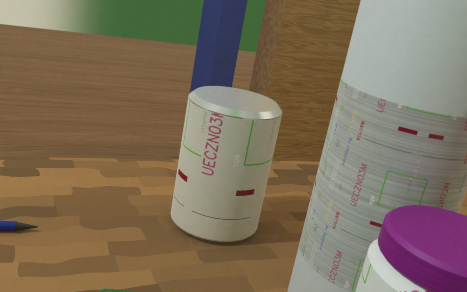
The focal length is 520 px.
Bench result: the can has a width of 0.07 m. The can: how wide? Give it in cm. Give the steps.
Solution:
True size ≈ 7.0 cm, as given
Answer: 7.0 cm
